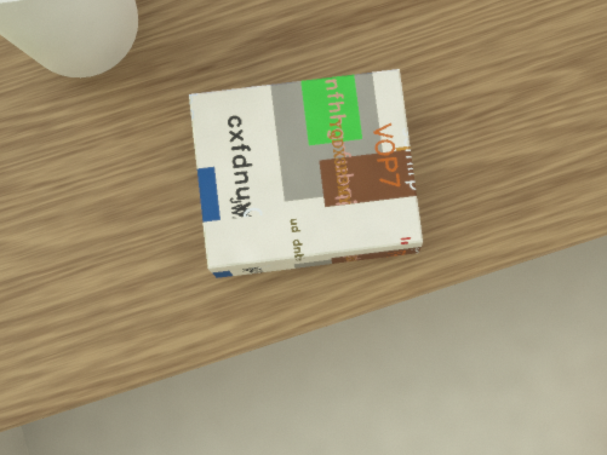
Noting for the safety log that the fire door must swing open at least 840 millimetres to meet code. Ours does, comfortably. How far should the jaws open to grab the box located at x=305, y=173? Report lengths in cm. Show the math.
Depth ≈ 44.1 cm
Edges: (199, 186), (411, 160)
Apparent span = sqrt((411 - 199)^2 + (186 - 160)^2) = 214 px
Focal length ≈ 1100 px
Real span = depth * apparent span / focal length = 44.1 * 214 / 1100 = 8.6 cm
